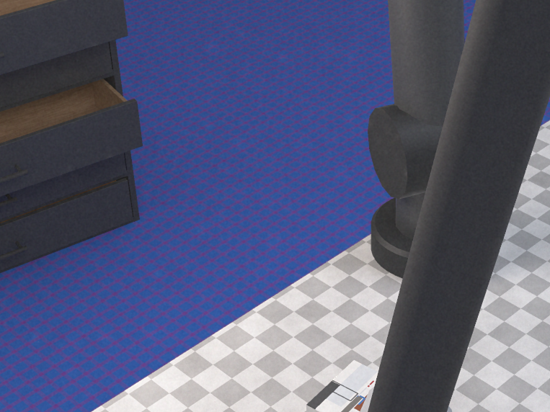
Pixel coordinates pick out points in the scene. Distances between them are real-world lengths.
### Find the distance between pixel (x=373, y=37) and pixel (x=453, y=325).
around 271.4 cm

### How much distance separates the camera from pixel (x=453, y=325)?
around 72.6 cm

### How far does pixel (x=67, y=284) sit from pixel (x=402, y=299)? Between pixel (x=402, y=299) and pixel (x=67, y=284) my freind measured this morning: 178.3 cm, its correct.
178.3 cm

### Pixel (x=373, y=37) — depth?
around 323.6 cm

